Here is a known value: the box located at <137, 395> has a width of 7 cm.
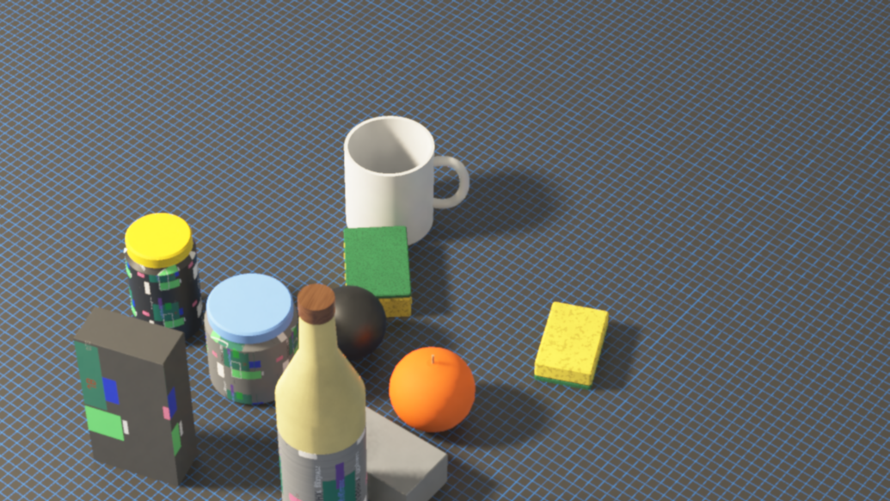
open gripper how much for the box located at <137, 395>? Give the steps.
Actual size = 7.0 cm (as stated)
No estimate is needed, so the answer is 7.0 cm.
